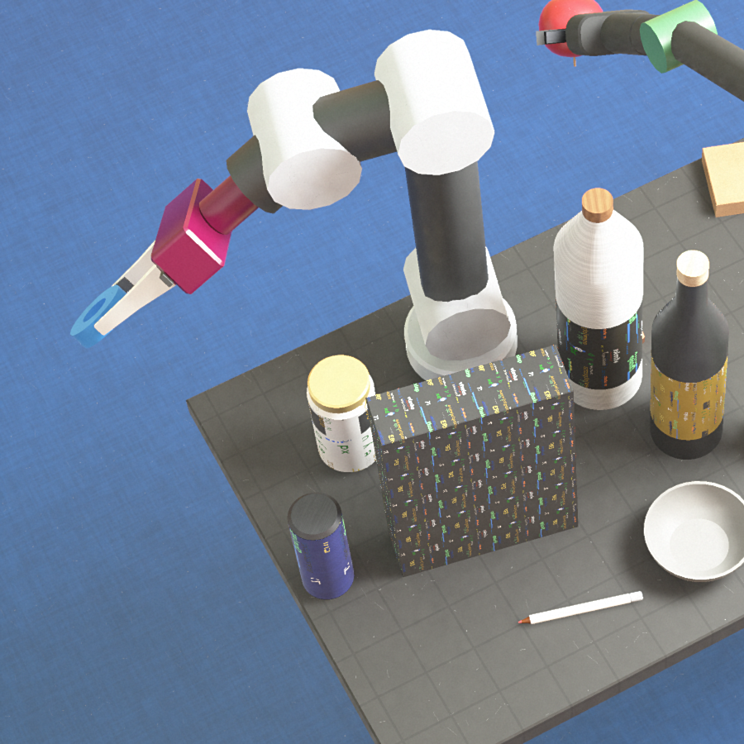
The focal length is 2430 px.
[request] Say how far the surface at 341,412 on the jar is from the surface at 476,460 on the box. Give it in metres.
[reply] 0.18m
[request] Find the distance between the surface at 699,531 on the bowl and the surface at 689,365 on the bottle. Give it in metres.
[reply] 0.2m
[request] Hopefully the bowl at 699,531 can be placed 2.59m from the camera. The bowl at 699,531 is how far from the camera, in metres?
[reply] 2.47m
